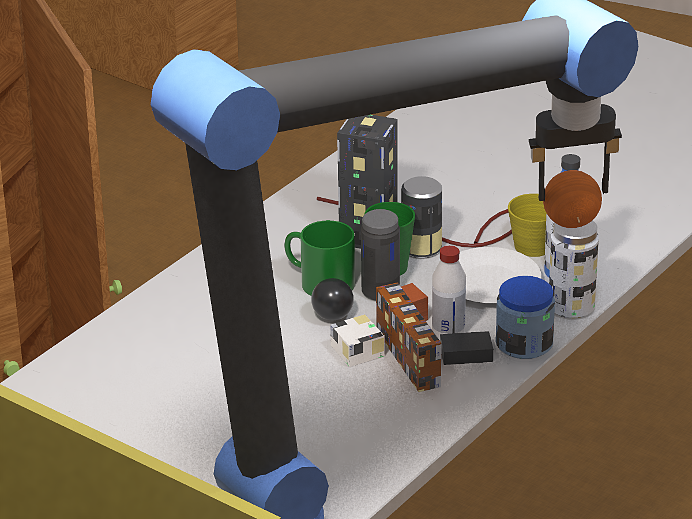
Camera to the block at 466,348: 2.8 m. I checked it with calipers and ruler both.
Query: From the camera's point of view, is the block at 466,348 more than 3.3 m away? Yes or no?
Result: no
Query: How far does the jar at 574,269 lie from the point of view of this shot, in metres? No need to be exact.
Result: 2.8
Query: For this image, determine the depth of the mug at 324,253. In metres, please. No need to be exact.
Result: 2.9
